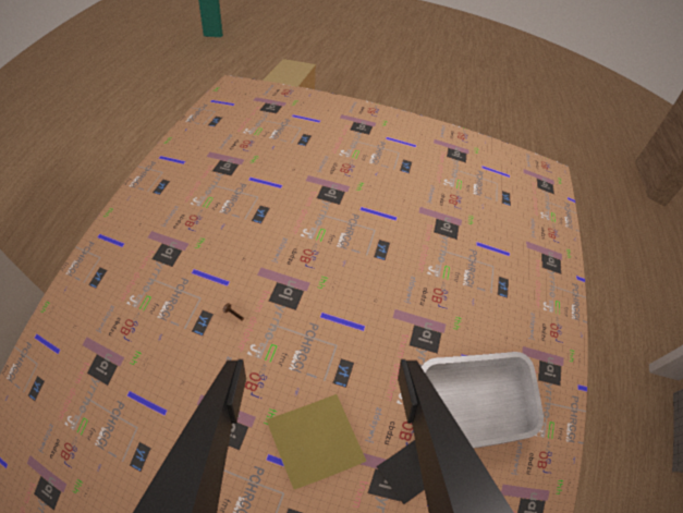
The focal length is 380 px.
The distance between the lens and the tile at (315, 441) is 40.3 centimetres.
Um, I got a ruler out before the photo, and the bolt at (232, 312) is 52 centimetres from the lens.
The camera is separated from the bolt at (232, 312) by 52 centimetres.
